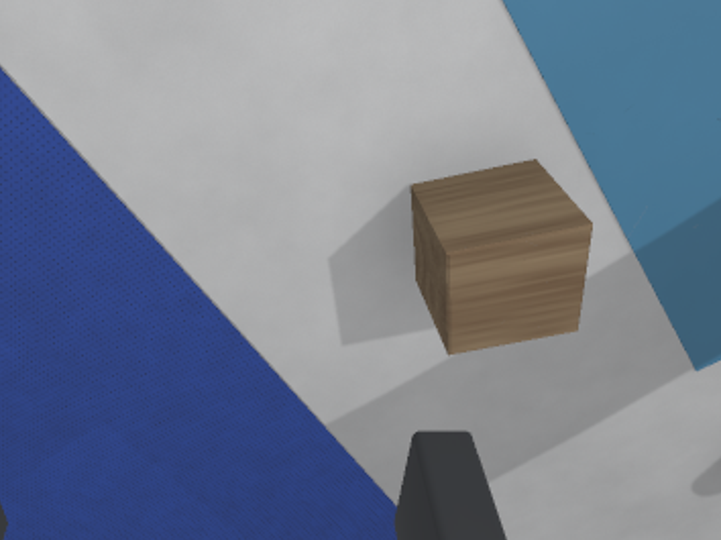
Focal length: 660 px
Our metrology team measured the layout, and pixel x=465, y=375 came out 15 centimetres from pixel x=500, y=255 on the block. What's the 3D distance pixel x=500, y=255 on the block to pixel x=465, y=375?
15 centimetres
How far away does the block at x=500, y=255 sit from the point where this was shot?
29 centimetres
